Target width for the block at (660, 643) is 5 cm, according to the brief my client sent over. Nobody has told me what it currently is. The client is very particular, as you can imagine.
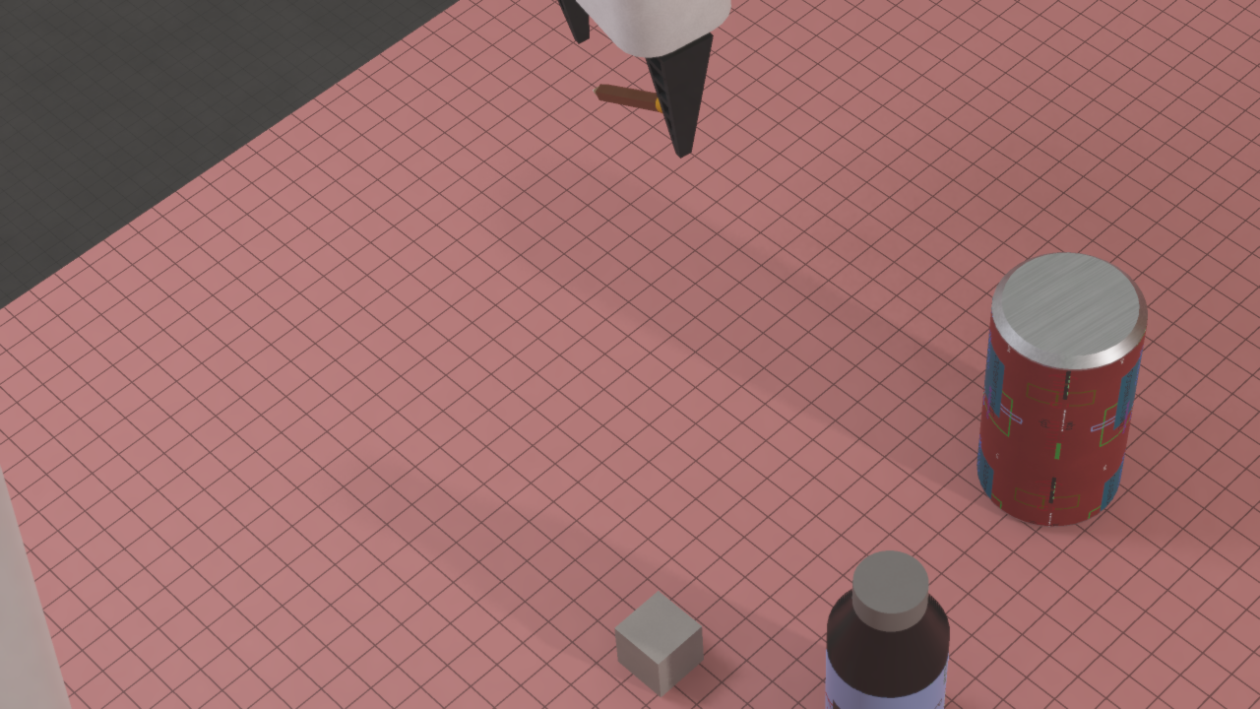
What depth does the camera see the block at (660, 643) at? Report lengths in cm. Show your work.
Actual size ≈ 3.6 cm
Edges: (631, 671), (688, 615)
Size in the image = √((688 - 631)² + (671 - 615)²) = 80 px
Focal length ≈ 2430 px
Depth = focal length × actual size / size in the image = 2430 × 3.6 / 80 = 109.3 cm
